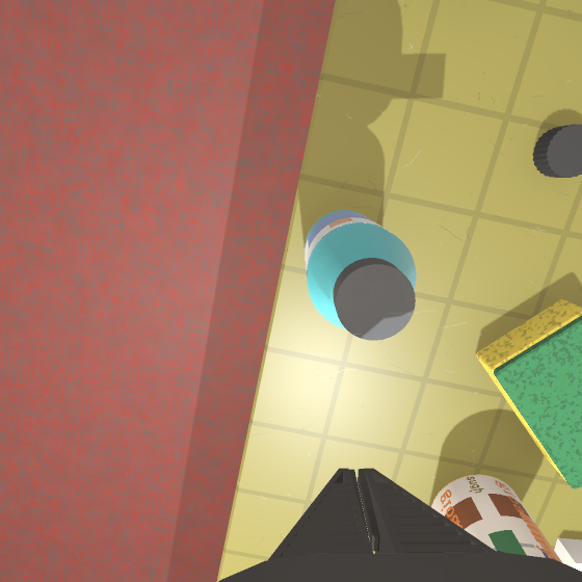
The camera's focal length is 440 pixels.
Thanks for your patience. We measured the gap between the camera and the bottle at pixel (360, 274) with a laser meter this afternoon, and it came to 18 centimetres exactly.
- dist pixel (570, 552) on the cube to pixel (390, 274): 34 centimetres
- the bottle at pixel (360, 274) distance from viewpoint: 18 centimetres
